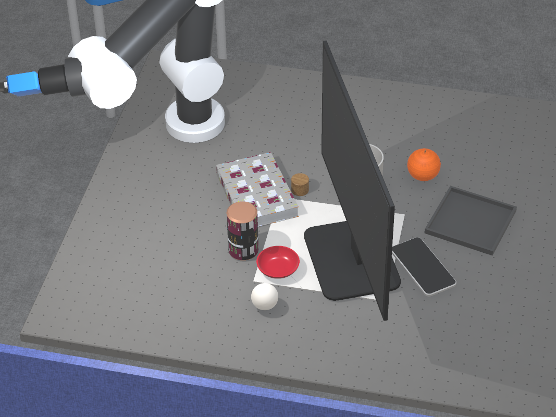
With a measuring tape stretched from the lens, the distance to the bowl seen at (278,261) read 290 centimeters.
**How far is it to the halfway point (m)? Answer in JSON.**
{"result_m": 1.45}

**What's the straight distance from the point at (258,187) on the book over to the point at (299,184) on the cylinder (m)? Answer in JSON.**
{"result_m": 0.09}

